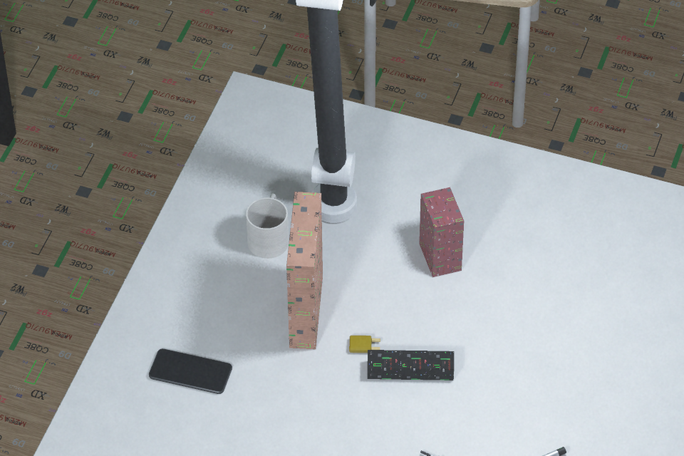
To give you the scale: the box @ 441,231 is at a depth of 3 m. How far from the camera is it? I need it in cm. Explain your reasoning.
Depth ≈ 300.0 cm, as given
Answer: 300.0 cm
